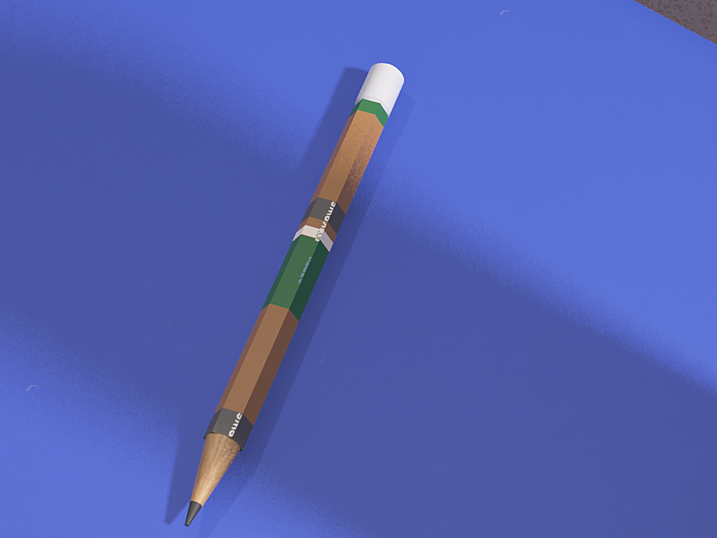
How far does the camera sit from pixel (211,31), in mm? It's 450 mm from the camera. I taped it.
450 mm

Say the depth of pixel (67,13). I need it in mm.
453 mm

